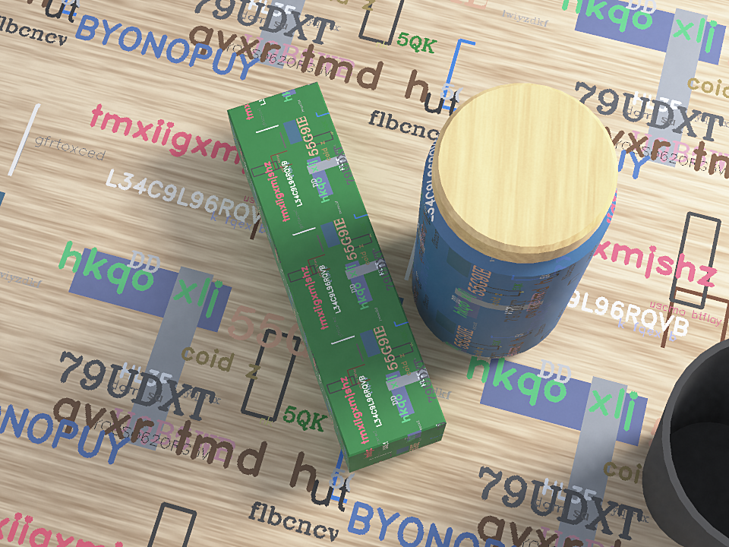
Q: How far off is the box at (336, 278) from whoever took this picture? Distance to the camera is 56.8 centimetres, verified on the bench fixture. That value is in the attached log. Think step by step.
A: Distance from the camera ≈ 56.8 cm (as stated)
There's nothing to calculate: the depth is 56.8 cm.
